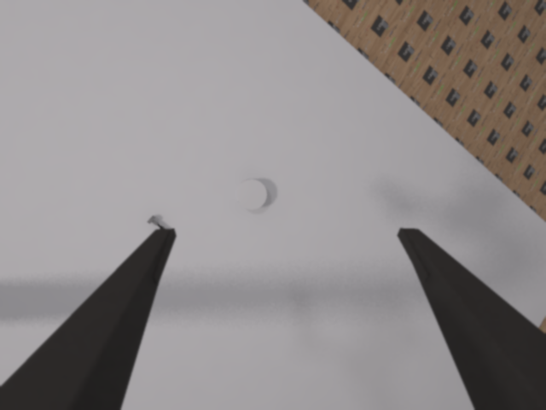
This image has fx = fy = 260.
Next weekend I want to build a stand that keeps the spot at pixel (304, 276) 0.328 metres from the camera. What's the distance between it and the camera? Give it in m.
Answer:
0.433 metres.
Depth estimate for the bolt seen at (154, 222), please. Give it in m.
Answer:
Roughly 0.359 metres.
